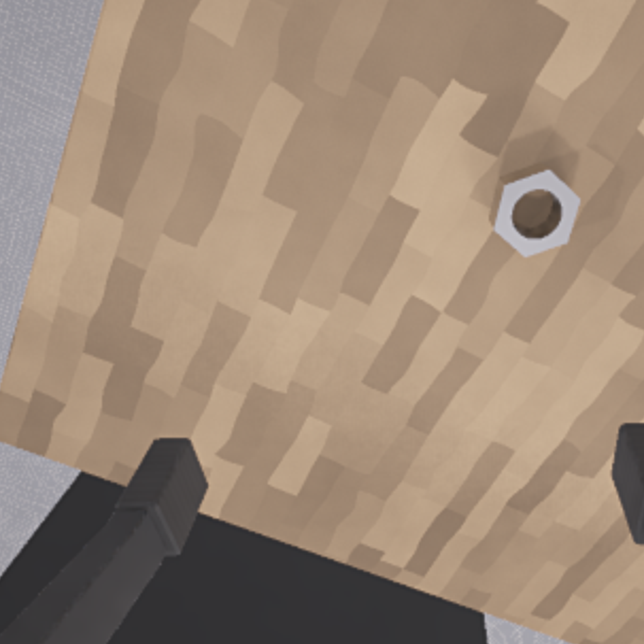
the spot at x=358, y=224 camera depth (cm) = 25.1
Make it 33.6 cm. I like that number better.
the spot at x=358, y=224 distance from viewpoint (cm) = 25.1
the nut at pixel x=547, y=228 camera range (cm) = 23
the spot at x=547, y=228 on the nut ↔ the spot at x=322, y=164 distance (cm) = 9.9
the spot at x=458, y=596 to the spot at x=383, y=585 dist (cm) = 38.4
